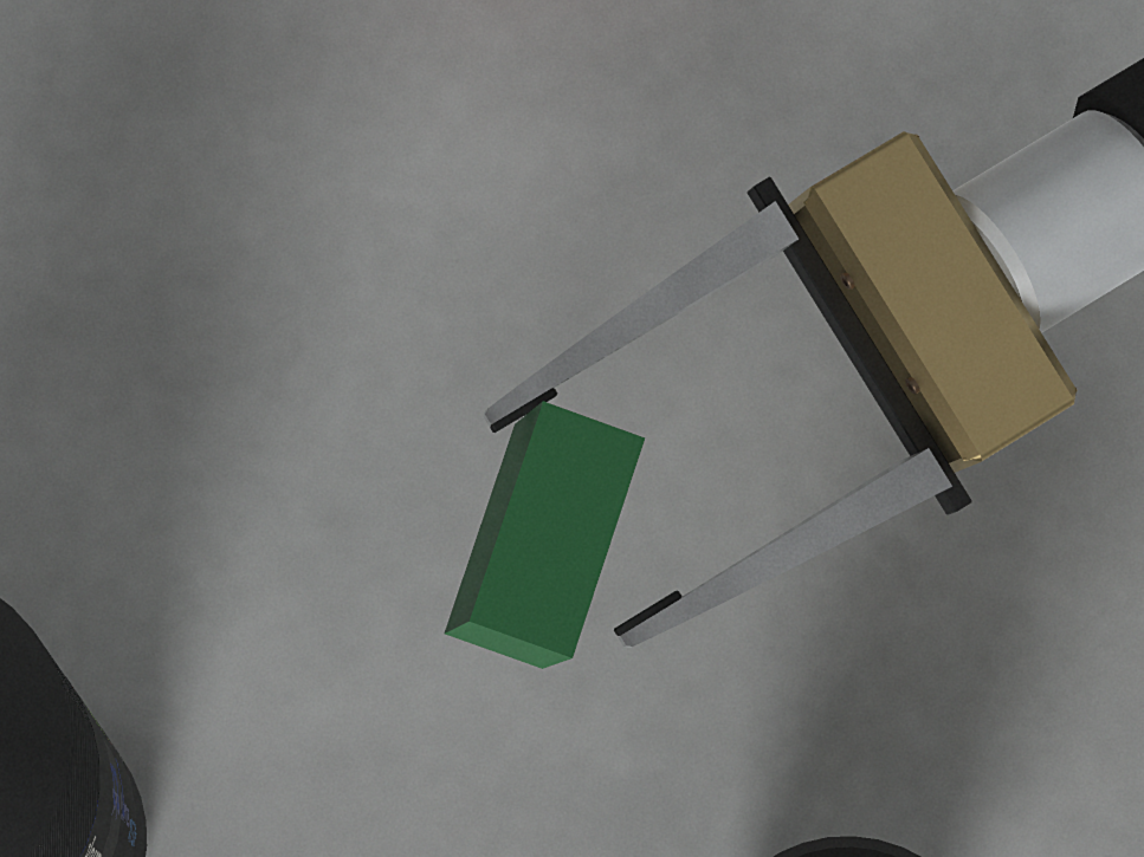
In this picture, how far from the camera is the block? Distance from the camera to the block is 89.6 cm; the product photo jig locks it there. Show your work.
Depth ≈ 89.6 cm (given)
So the depth is 89.6 cm.
